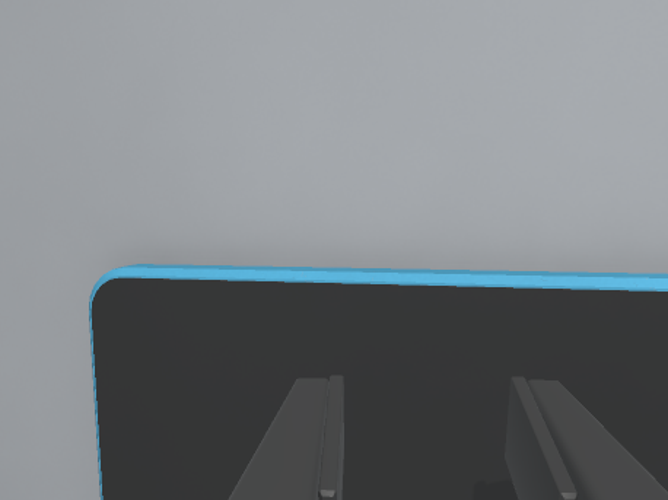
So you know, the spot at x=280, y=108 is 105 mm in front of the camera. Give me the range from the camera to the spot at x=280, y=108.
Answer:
105 mm
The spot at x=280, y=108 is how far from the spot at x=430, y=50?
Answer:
about 26 mm
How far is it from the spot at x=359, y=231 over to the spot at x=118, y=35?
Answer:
about 55 mm
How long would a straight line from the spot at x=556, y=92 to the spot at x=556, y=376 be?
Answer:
about 41 mm
